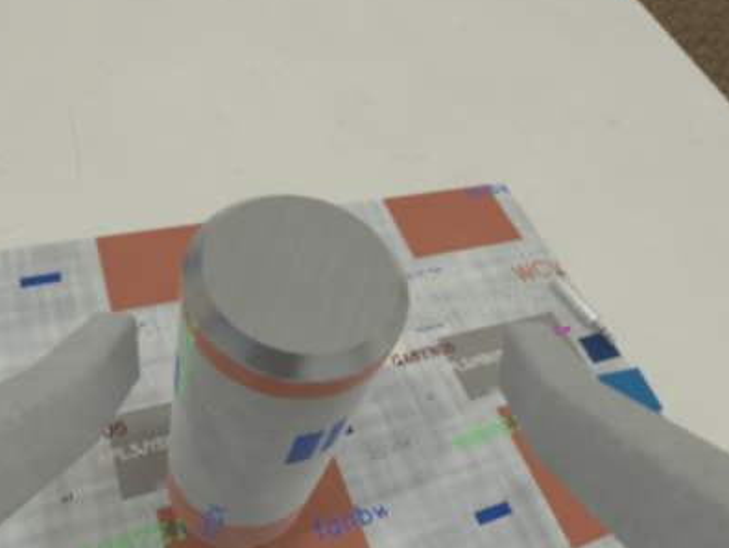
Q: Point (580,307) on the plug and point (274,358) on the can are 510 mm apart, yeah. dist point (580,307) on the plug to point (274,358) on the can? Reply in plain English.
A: Straight-line distance, point (580,307) on the plug to point (274,358) on the can: 510 mm.
